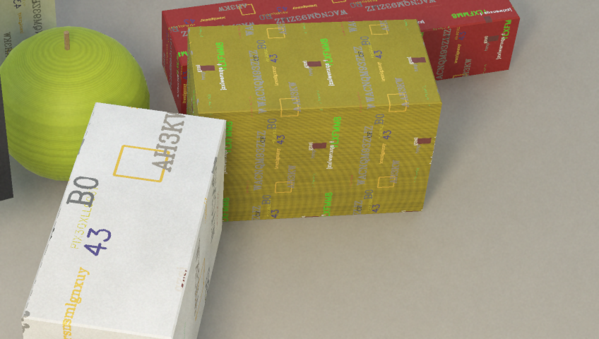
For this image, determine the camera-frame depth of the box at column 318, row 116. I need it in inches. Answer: 26.5 inches
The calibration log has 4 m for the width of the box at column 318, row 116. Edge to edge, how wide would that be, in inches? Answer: 4 m can't be right. It looks like about 4 inches.
